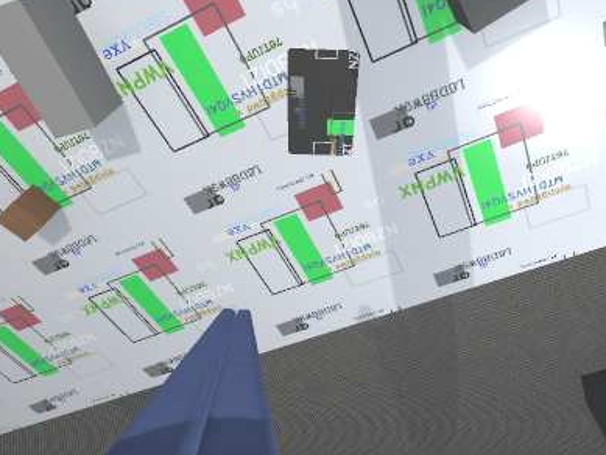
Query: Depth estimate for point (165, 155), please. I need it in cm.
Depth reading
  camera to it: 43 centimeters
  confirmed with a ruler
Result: 43 cm
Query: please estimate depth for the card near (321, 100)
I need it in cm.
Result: 39.1 cm
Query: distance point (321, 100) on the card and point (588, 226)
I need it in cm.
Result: 31.8 cm
